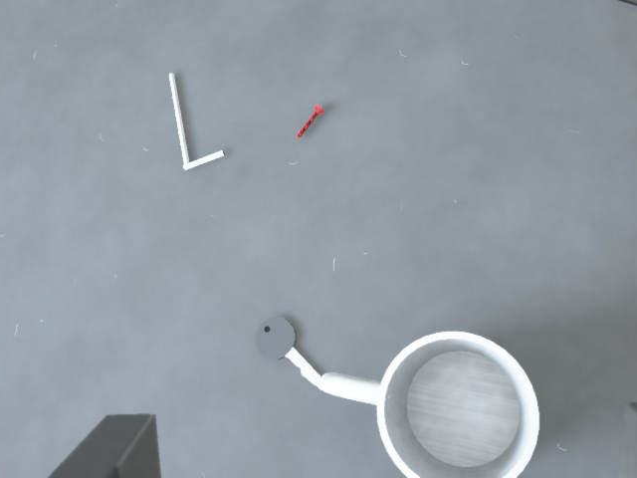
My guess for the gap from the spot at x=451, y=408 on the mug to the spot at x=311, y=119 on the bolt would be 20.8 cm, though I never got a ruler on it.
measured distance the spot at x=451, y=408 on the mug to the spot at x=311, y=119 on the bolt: 20.9 cm
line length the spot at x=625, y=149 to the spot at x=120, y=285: 34.1 cm
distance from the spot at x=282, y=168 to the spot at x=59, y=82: 22.9 cm
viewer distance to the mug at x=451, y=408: 28.1 cm
